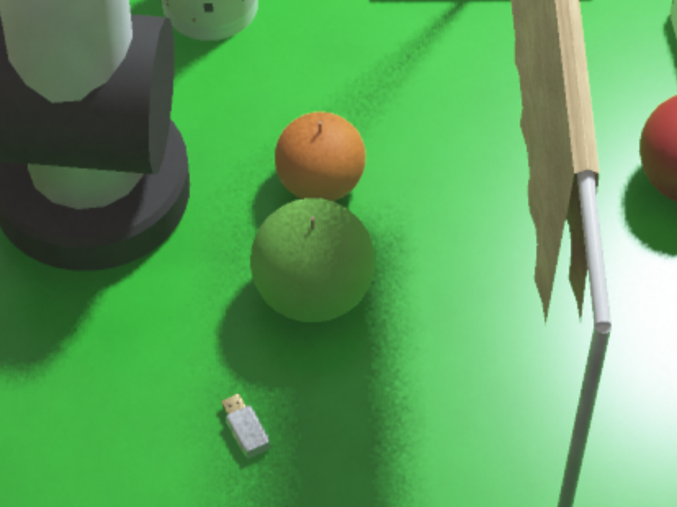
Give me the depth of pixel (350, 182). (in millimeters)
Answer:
1347 mm
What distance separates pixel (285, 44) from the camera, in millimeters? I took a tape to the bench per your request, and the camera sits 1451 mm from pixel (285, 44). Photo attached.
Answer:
1451 mm
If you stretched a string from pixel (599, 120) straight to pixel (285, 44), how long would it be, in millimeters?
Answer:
227 mm
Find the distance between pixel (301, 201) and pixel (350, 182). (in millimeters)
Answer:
61 mm
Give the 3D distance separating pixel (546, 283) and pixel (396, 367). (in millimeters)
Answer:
257 mm
